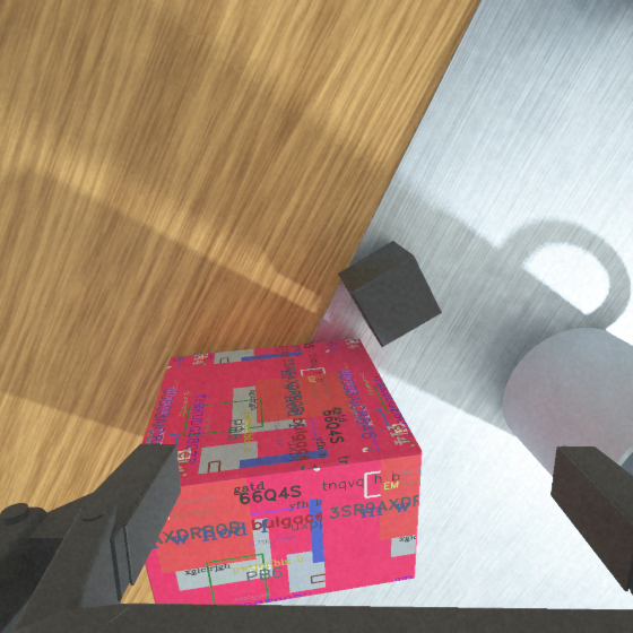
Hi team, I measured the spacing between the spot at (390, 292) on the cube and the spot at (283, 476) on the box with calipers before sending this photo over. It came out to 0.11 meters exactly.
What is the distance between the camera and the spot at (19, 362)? Roughly 0.266 meters.
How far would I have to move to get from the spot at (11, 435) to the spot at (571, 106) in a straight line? Roughly 0.386 meters.
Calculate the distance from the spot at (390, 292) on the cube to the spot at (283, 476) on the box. 0.11 meters.
